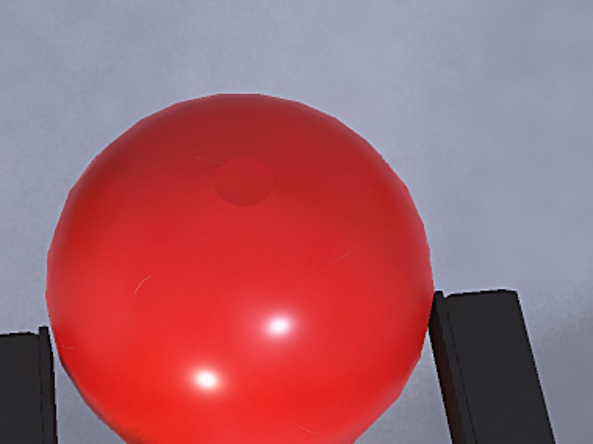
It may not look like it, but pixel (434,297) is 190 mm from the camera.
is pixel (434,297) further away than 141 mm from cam yes
